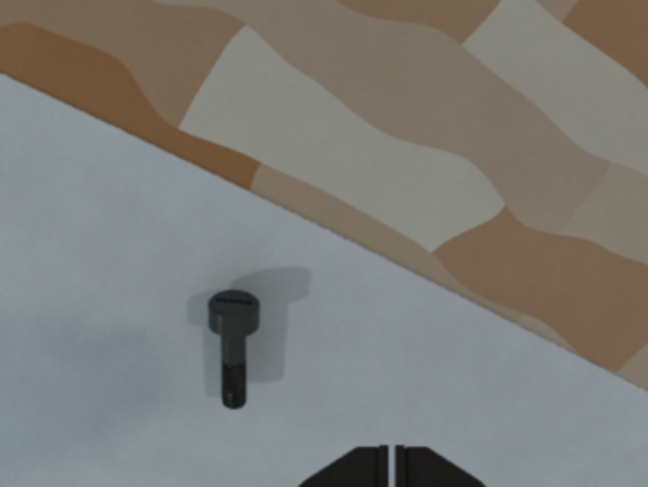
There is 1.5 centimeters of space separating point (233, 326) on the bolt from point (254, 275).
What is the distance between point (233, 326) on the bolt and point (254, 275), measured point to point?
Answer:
1.5 centimeters
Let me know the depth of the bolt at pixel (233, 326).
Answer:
14.5 centimeters
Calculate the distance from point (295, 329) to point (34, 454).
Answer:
10.6 centimeters
